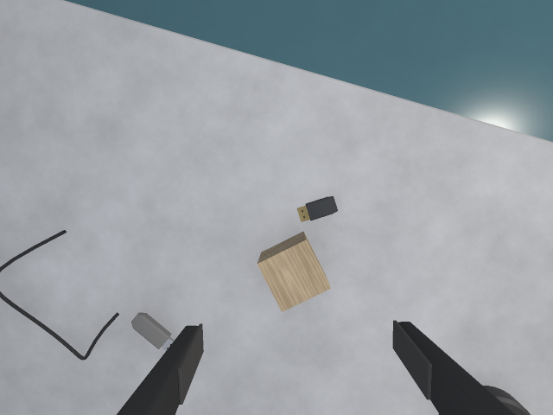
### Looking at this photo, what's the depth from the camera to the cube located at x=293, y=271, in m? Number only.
0.282

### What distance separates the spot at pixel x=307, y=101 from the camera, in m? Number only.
0.316

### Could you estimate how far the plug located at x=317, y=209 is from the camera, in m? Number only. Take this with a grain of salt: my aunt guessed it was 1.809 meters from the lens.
0.316

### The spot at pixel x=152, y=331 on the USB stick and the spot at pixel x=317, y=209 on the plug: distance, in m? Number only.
0.202

